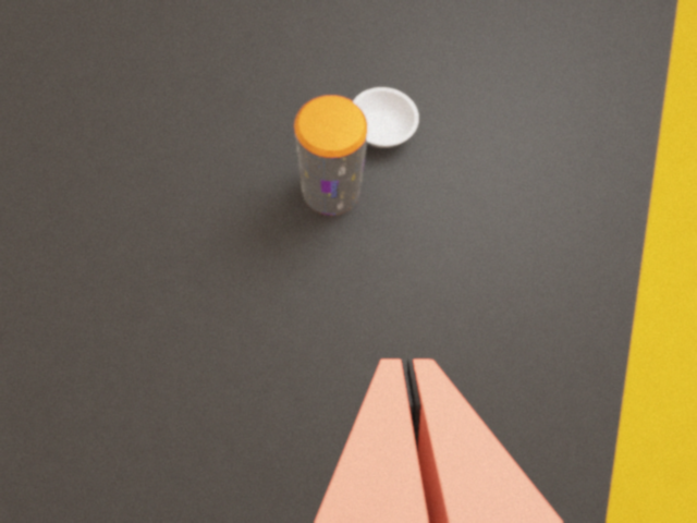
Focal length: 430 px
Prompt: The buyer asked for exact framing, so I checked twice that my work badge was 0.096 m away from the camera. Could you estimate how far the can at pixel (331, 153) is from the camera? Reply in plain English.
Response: It's roughly 0.371 m from the lens.

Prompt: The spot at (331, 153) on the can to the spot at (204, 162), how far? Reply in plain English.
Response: They're about 0.202 m apart.

